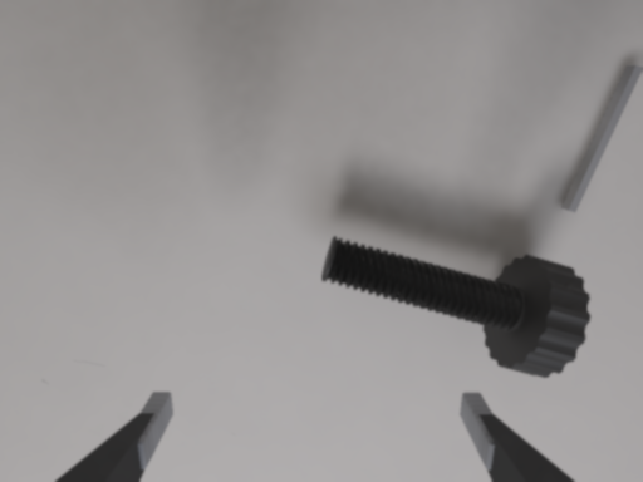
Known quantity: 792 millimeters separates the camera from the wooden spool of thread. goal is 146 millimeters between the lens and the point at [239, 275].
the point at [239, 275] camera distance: 192 millimeters
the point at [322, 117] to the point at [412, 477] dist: 194 millimeters
